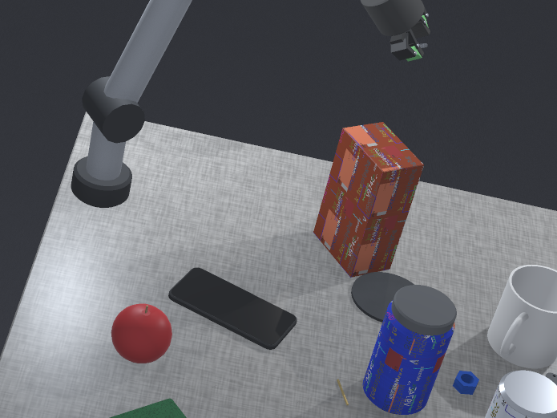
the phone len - 0.15 m
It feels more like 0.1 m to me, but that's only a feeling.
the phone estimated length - 0.15 m
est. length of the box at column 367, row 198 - 0.19 m
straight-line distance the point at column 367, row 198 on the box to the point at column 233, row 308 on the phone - 0.22 m
